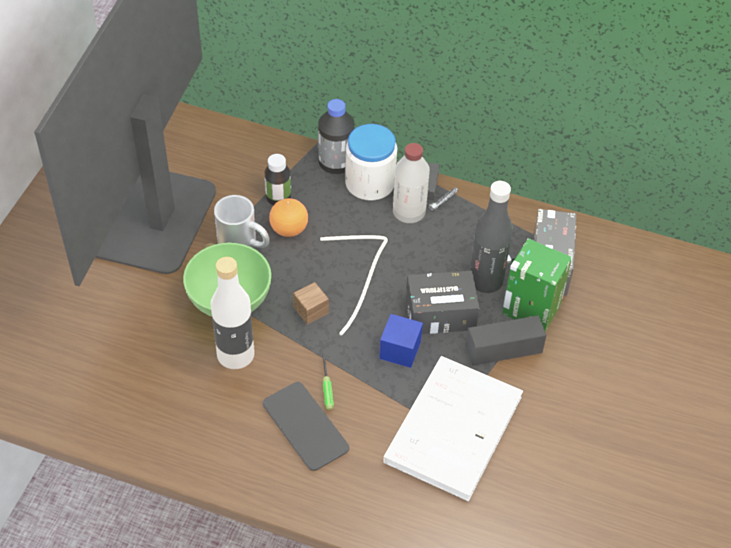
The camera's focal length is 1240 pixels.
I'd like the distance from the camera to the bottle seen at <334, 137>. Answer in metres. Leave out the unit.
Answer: 2.19
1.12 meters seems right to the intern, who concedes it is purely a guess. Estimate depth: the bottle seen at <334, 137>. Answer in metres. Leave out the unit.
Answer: 2.19
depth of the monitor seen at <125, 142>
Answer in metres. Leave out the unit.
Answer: 1.96
